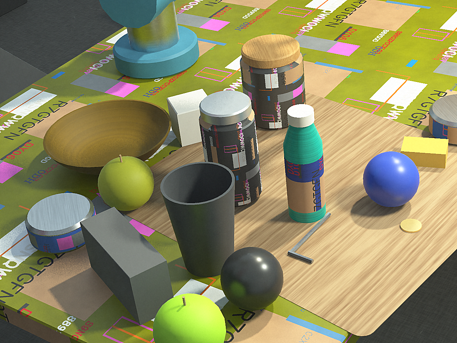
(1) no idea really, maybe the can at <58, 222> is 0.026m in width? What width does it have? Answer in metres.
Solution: 0.083m
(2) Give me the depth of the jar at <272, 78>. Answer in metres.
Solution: 1.149m
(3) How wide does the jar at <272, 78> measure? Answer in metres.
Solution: 0.086m
